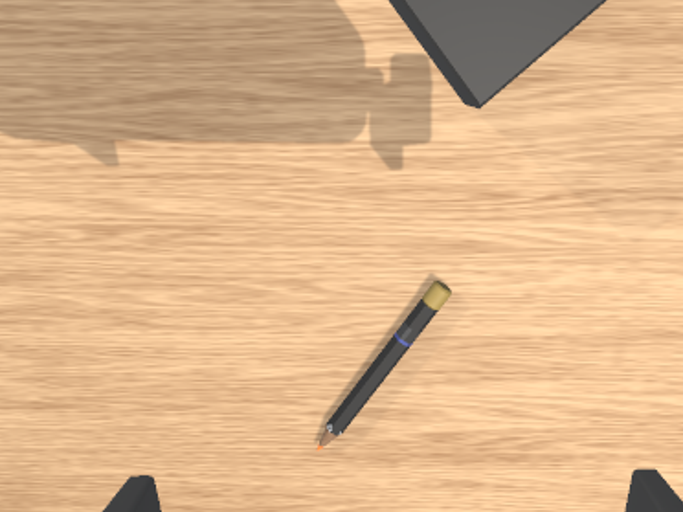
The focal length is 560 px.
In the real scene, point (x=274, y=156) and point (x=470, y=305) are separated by 12 cm, point to point.
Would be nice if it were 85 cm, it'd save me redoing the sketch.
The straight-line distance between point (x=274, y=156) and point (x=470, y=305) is 12 cm.
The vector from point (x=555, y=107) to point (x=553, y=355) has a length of 12 cm.
